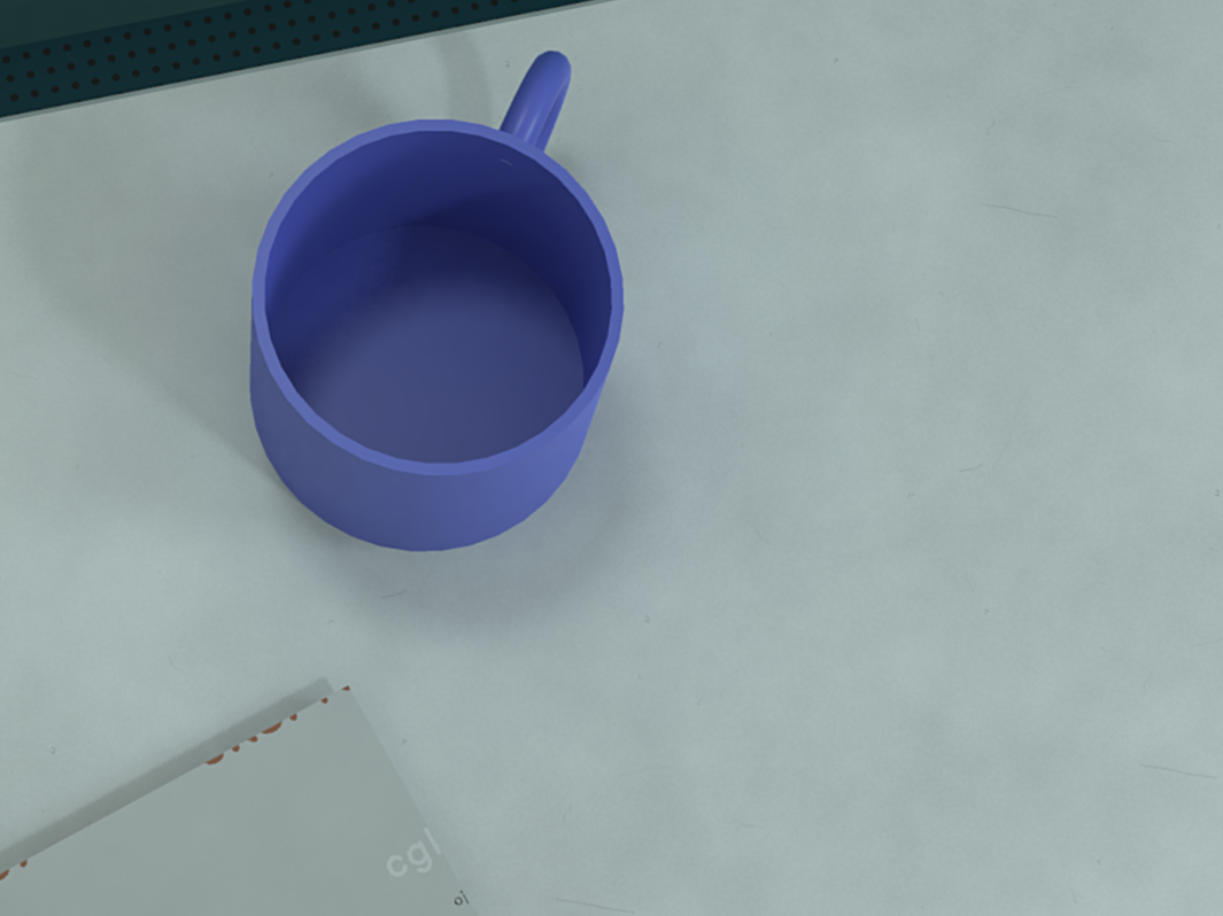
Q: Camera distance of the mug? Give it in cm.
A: approx. 103.9 centimeters
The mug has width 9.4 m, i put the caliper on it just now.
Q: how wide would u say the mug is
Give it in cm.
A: 9.4 m can't be right. It looks like about 9.4 centimeters.
